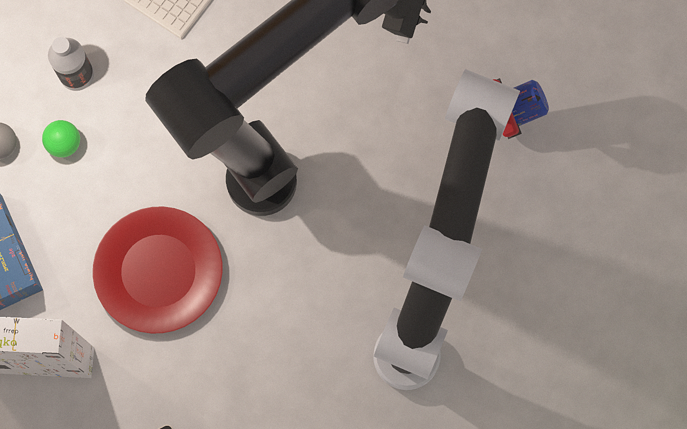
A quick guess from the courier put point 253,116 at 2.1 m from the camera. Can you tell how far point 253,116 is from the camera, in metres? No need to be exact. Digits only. 2.5
